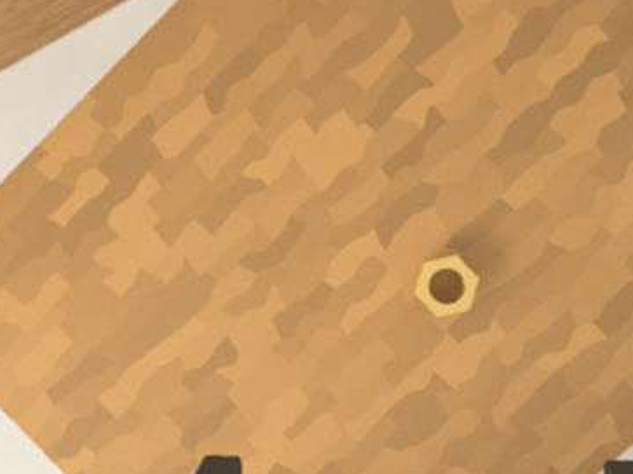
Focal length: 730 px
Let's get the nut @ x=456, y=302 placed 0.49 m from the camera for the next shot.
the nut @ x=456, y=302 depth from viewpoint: 0.412 m
